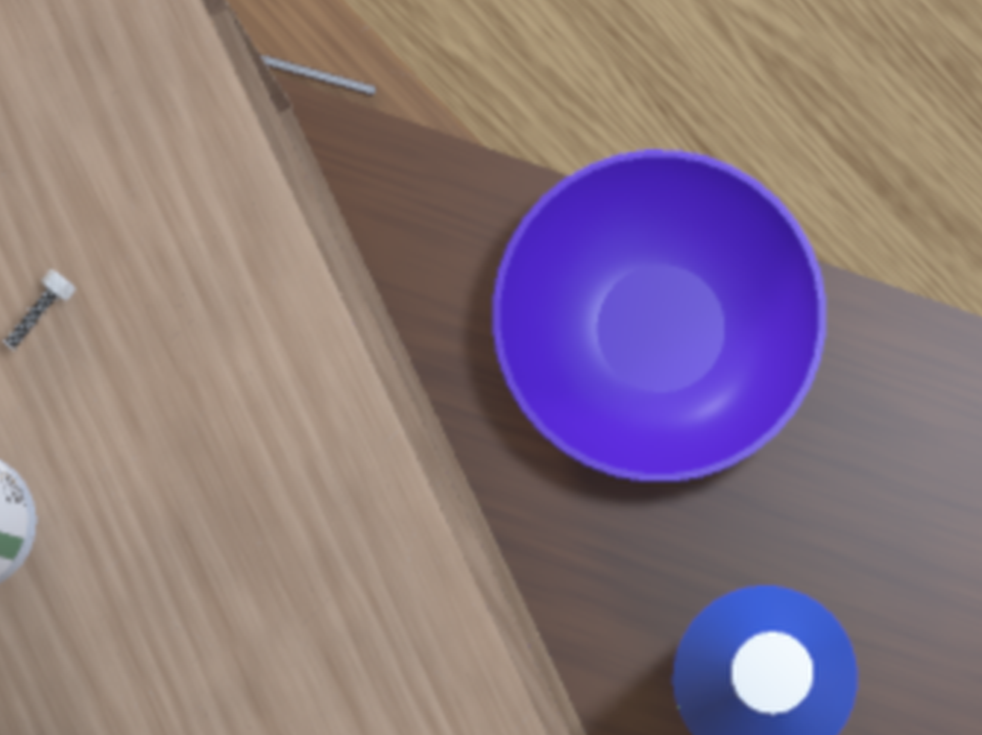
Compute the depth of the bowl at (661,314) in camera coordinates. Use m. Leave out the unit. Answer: 1.53
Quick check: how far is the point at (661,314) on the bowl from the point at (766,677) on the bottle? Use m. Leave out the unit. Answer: 0.35
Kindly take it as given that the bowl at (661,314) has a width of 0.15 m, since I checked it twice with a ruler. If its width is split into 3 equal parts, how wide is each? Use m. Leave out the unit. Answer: 0.05
